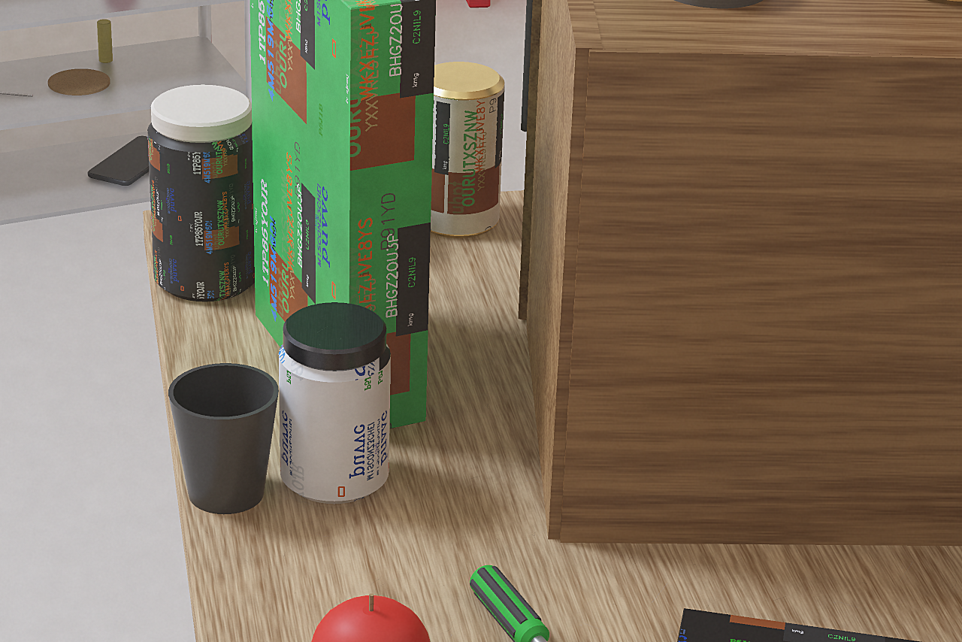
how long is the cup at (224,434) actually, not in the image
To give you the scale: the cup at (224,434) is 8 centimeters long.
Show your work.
Actual size: about 8.0 cm (your figure)
Answer: 8.0 cm
